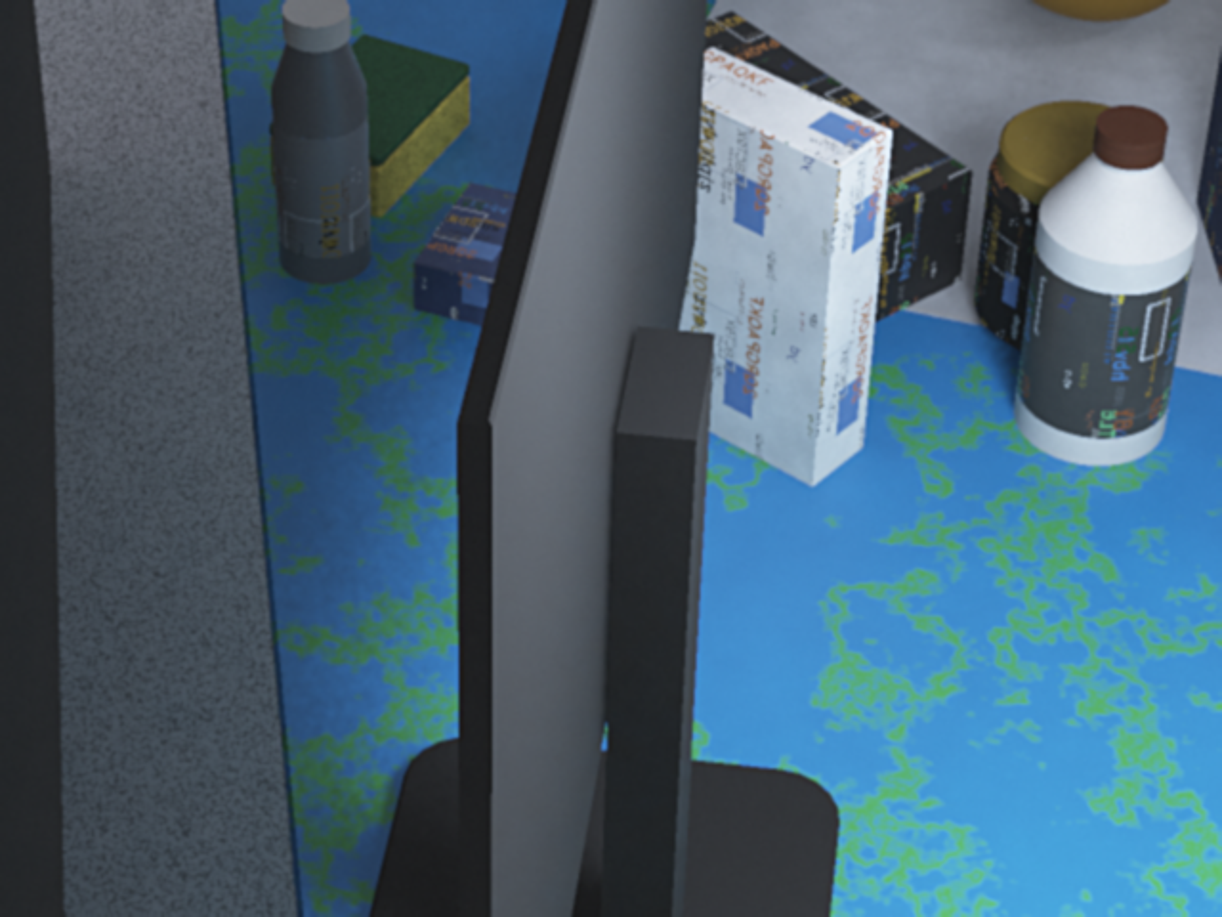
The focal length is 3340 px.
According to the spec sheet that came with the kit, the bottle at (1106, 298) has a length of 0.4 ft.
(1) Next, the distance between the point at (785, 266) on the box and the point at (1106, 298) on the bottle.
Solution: Straight line: 0.3 ft.
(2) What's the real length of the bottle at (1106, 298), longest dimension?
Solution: It's 0.4 ft long.
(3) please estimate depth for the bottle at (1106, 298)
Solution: Depth: 3.5 ft.
